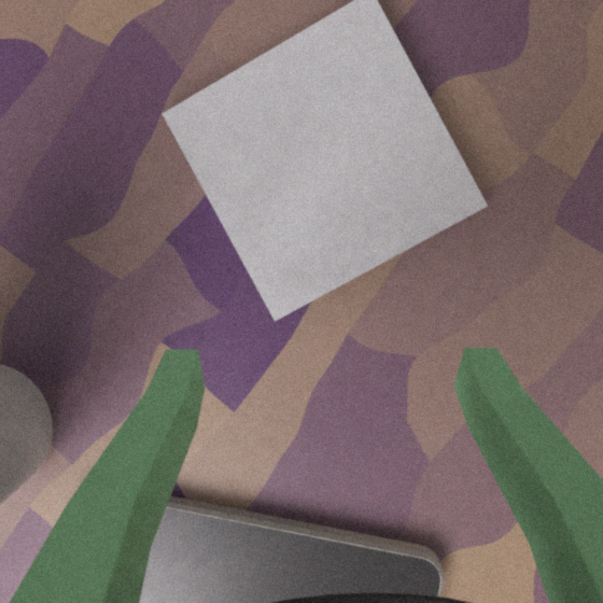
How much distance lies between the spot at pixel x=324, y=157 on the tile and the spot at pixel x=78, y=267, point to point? 0.111 metres
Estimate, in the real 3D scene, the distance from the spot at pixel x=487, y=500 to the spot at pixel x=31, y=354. 0.198 metres
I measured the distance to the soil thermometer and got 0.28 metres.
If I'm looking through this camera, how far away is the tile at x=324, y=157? 0.186 metres
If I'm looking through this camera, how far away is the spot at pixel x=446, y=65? 0.19 metres
